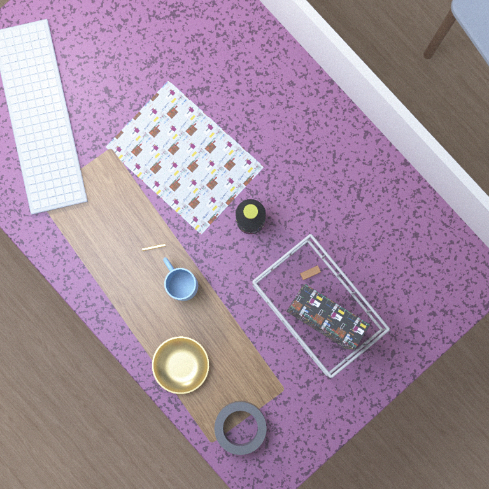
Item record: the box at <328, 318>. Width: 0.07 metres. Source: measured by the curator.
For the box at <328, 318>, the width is 0.07 metres.
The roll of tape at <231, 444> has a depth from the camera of 2.23 metres.
